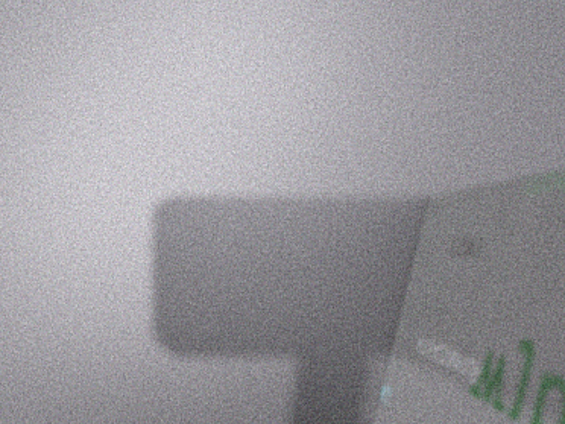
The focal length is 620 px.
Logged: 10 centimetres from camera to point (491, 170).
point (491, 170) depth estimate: 10 centimetres
